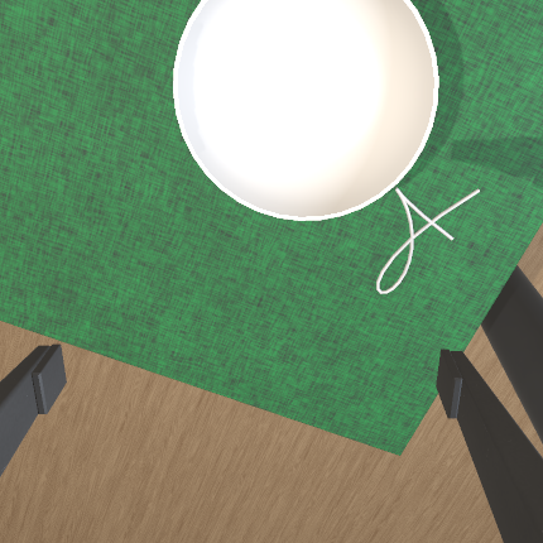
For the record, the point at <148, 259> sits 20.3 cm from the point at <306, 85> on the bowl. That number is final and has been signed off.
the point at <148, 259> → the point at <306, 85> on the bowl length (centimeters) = 20.3
